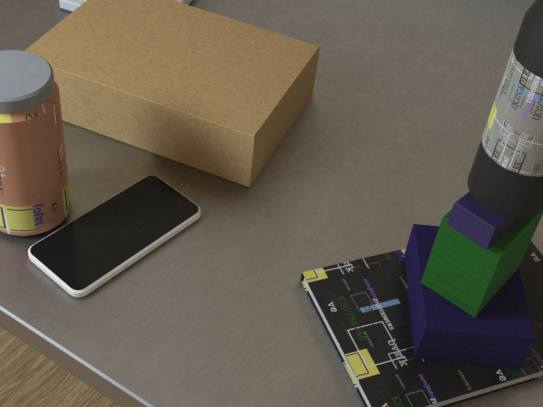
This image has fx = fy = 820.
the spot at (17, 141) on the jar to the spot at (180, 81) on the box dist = 20.6 centimeters
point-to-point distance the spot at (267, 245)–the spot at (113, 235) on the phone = 13.8 centimeters
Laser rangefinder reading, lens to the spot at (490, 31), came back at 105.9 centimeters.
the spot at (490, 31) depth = 105.9 centimeters
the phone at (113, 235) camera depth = 72.8 centimeters
